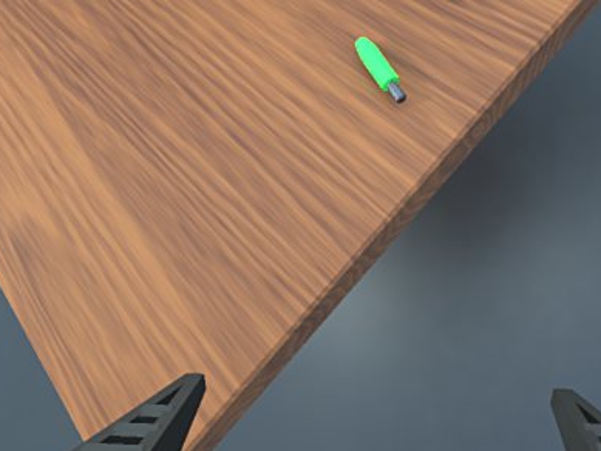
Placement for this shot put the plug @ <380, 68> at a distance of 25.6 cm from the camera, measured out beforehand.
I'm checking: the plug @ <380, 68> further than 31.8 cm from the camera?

No

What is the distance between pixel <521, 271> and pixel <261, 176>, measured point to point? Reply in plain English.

108.5 cm

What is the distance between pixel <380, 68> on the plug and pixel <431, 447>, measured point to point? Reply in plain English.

It comes to 120.2 cm.

